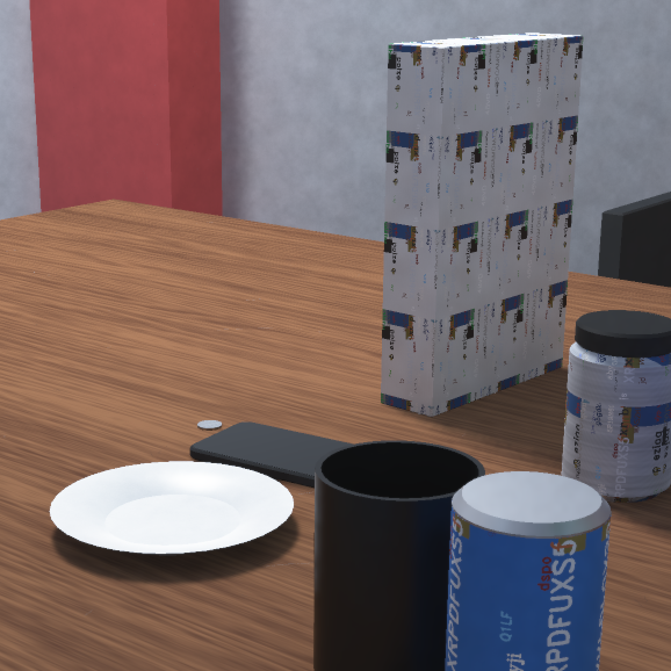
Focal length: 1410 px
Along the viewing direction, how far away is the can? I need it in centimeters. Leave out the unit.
57.4
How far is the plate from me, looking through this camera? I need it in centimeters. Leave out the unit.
88.7
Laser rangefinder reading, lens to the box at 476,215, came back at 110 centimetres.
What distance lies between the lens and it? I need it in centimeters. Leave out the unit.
110
